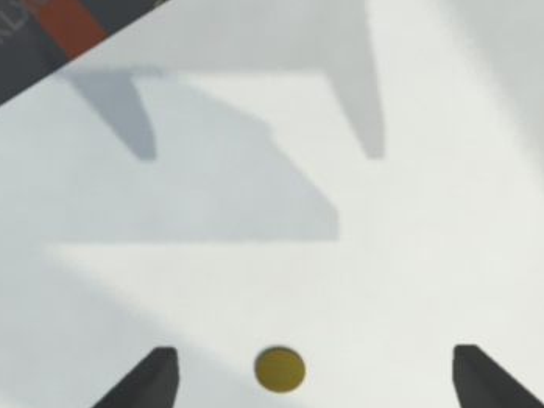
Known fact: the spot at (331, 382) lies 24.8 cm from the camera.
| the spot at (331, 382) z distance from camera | 24.8 cm |
